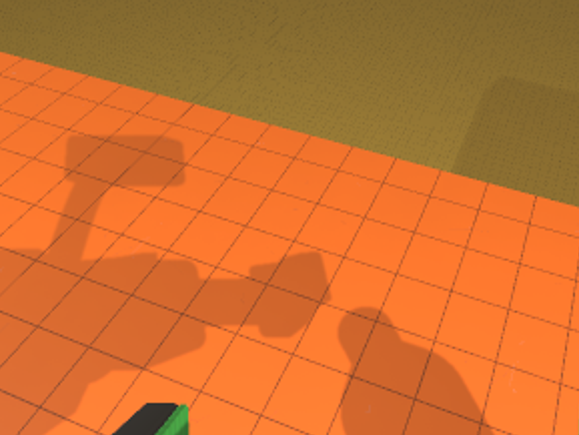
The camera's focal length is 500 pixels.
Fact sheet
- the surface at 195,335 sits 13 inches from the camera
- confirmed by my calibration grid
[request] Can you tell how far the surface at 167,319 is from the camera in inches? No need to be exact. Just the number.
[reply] 13
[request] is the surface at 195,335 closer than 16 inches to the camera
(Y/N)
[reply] Y
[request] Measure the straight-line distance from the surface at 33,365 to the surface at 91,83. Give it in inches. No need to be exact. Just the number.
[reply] 12
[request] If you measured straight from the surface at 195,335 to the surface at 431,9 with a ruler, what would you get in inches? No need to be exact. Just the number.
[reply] 90
